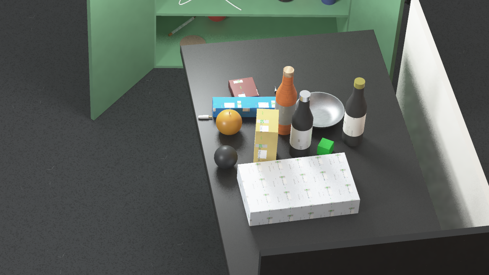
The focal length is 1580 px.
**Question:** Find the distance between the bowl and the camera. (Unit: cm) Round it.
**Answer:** 462 cm

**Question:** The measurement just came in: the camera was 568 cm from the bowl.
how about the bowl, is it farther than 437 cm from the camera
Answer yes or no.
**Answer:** yes

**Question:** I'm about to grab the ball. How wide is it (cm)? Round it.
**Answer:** 8 cm

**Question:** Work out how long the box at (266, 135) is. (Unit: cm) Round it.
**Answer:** 18 cm

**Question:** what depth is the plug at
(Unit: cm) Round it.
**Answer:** 562 cm

